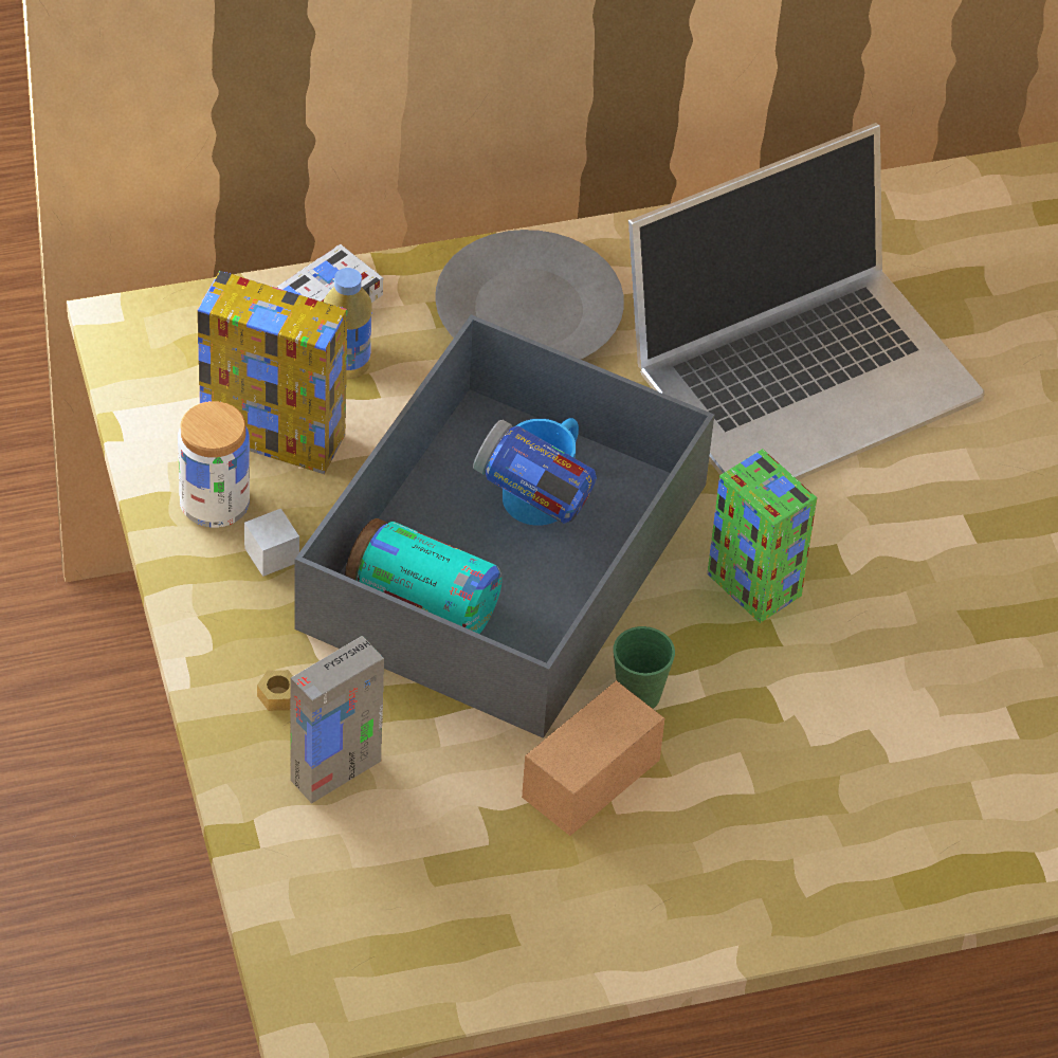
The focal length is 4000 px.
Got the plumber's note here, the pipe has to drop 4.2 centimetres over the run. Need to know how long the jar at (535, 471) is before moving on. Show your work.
Distance from the camera: about 427.3 cm
Edges: (483, 441), (585, 500)
Apparent size = sqrt((585 - 483)^2 + (500 - 441)^2) = 118 px
Physical size = distance from the camera * apparent size / focal length = 427.3 * 118 / 4000 = 12.6 cm
